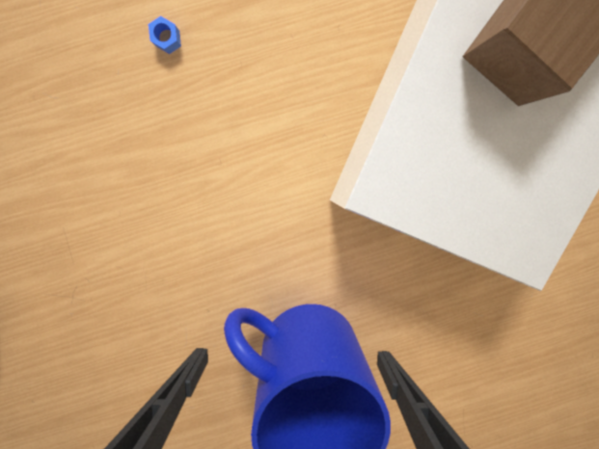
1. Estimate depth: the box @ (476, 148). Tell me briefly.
15.2 centimetres, roughly.
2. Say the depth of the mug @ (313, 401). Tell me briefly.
Maybe 21.8 centimetres.
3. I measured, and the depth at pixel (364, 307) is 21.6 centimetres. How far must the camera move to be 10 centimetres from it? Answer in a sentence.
That would be 11.6 centimetres.
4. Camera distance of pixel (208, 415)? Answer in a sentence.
The camera is 22.5 centimetres from pixel (208, 415).
